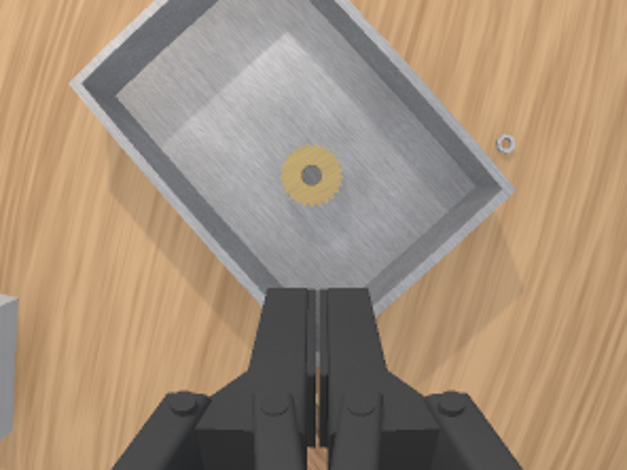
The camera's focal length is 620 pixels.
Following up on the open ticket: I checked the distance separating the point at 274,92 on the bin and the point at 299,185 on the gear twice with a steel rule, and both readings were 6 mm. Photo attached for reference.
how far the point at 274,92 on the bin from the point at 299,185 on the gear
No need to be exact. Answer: Roughly 6 centimetres. The 6 mm figure must have the wrong number or unit.
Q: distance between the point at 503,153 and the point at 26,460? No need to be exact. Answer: ~36 centimetres
